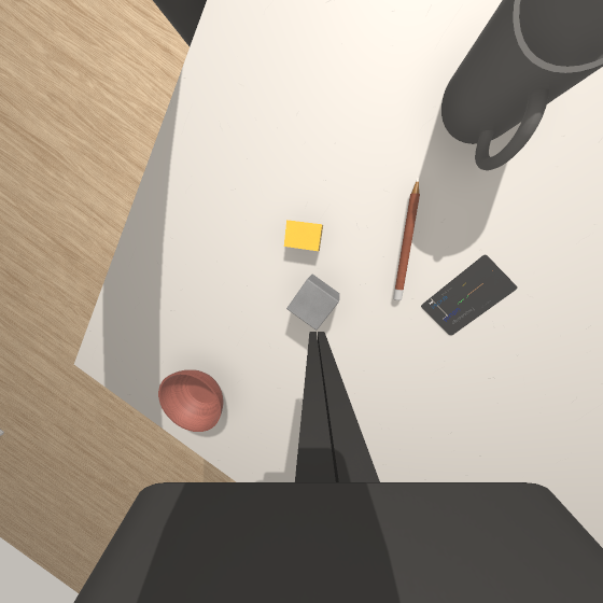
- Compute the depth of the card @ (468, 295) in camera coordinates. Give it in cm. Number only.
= 26
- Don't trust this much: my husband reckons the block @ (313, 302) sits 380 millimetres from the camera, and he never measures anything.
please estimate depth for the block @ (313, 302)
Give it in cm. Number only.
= 25.1
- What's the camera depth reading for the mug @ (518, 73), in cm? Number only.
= 14.2
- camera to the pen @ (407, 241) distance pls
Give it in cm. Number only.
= 25
